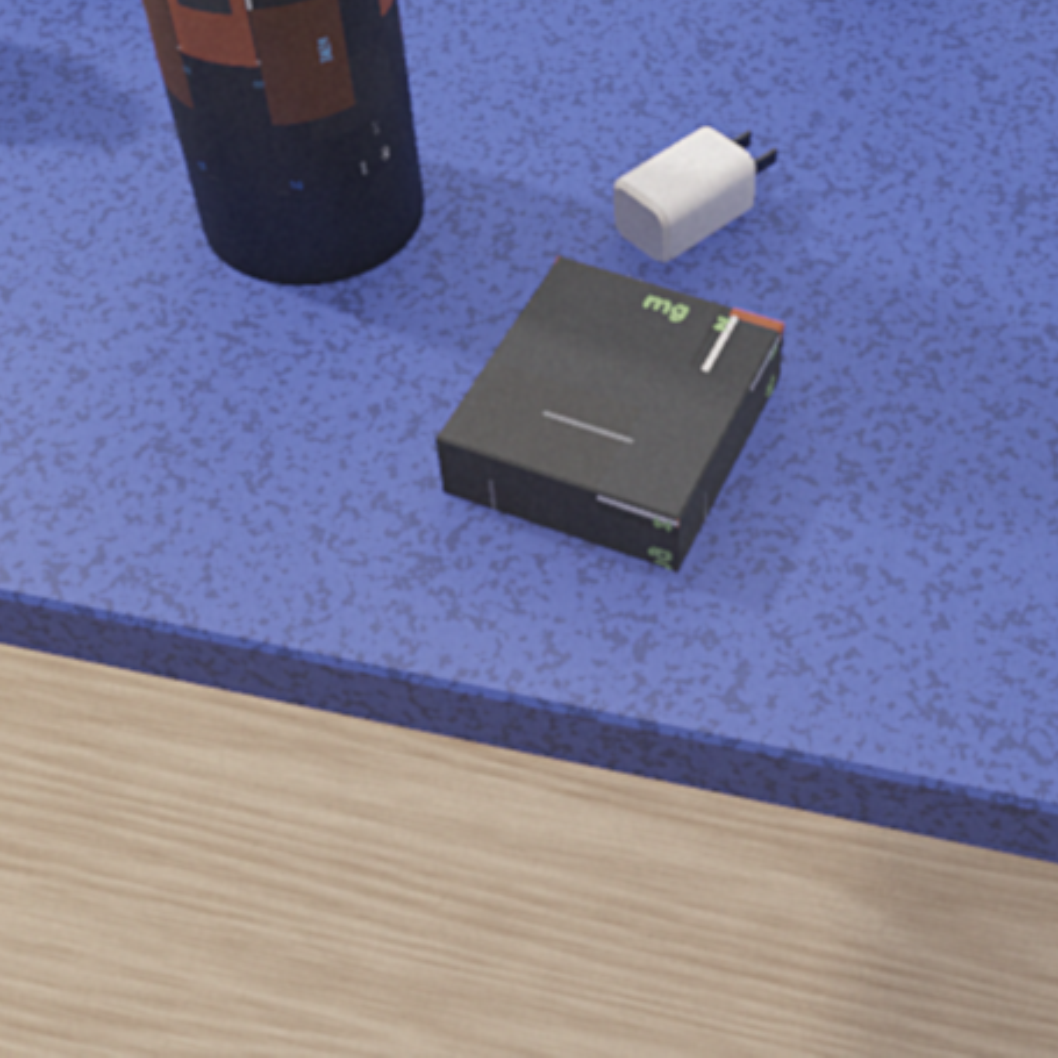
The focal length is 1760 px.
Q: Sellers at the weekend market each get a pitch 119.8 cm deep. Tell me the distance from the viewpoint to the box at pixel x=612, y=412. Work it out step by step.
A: Real span ≈ 8.0 cm
Edge pixels: (487, 365), (740, 451)
Span in the image = √((740 − 487)² + (451 − 365)²) = 267 px
Depth = focal length × real span ÷ span in the image = 1760 × 8.0 ÷ 267 = 52.7 cm
